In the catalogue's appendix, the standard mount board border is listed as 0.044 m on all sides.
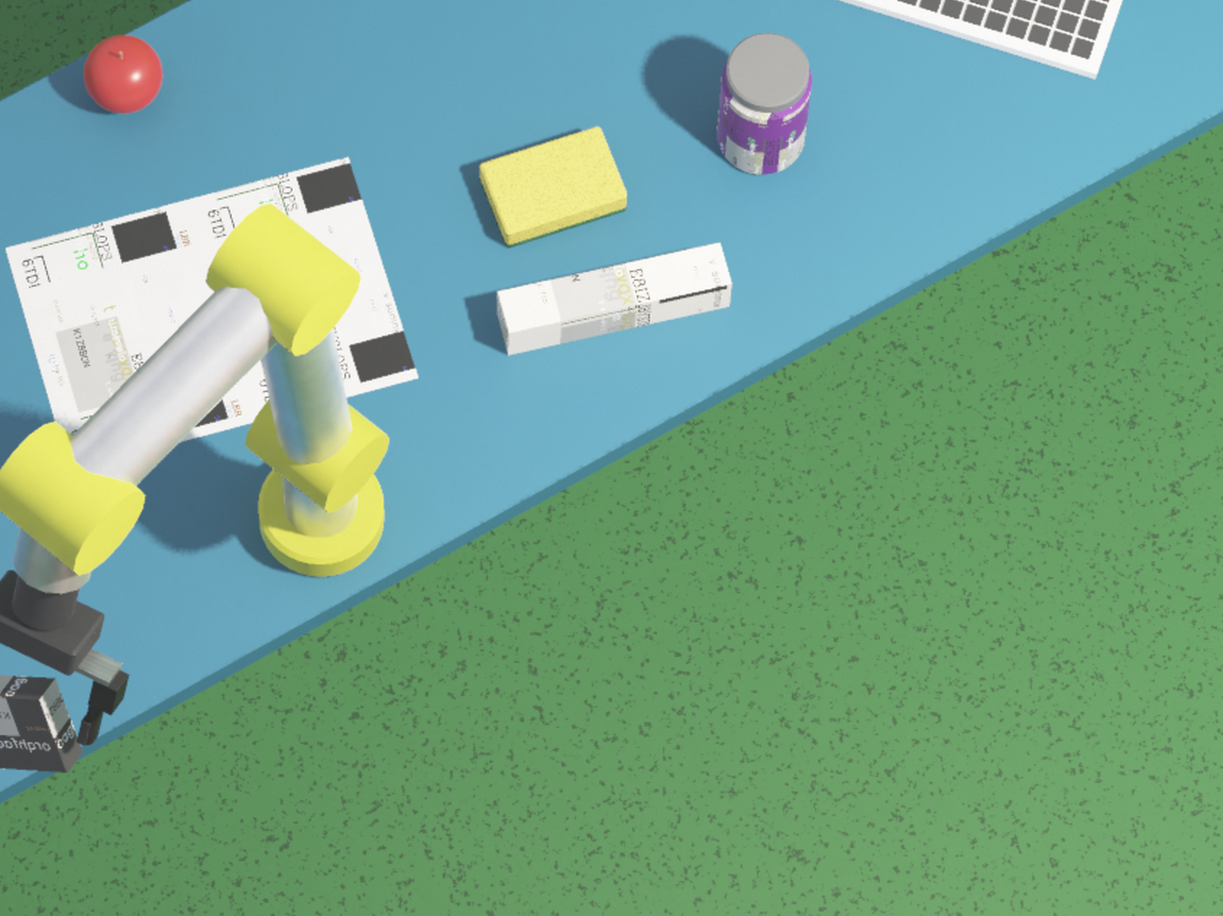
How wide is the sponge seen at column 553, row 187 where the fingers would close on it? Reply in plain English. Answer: Around 0.07 m, I'd say.
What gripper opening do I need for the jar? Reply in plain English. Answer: Looks like 0.07 m.
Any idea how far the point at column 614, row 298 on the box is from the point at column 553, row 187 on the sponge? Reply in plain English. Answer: That's roughly 0.12 m.
